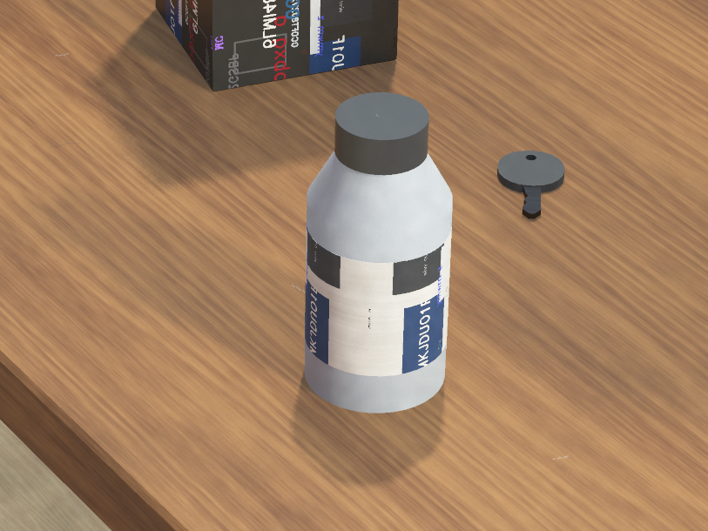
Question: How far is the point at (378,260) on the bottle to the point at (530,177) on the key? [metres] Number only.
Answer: 0.166

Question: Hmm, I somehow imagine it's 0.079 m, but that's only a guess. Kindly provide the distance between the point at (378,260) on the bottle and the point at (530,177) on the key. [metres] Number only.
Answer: 0.166

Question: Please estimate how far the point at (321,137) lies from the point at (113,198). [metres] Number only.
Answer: 0.088

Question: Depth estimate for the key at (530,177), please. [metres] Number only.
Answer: 1.151

